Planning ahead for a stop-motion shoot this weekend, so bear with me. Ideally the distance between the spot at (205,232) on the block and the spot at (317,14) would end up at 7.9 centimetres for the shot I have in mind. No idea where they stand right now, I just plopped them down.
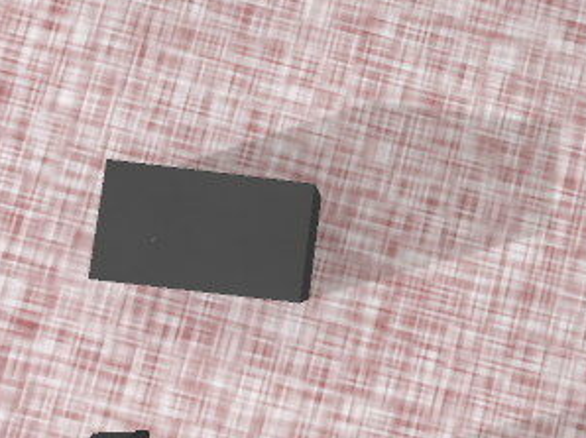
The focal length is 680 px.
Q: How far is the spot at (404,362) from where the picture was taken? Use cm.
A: 27
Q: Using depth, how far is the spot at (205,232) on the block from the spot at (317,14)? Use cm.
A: 10.8
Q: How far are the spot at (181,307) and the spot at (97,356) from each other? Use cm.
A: 3.8
